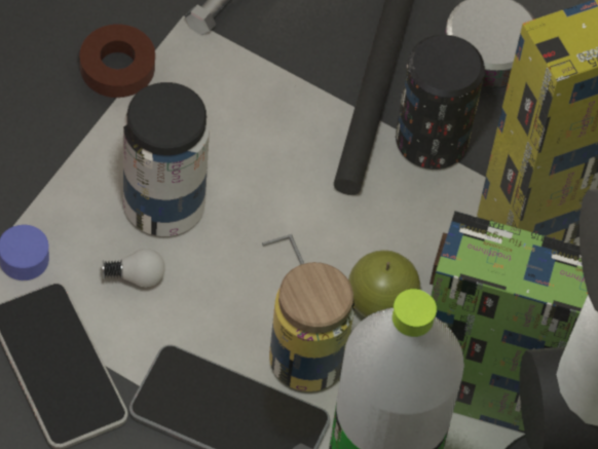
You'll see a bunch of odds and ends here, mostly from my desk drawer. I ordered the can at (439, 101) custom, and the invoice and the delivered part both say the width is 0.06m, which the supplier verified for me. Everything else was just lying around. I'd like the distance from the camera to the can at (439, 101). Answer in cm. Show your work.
Actual size ≈ 6.0 cm (as stated)
Edge pixels: (401, 93), (476, 110)
Apparent size = √((476 - 401)² + (110 - 93)²) = 77 px
Focal length ≈ 2380 px
Depth = focal length × actual size / apparent size = 2380 × 6.0 / 77 = 185.5 cm
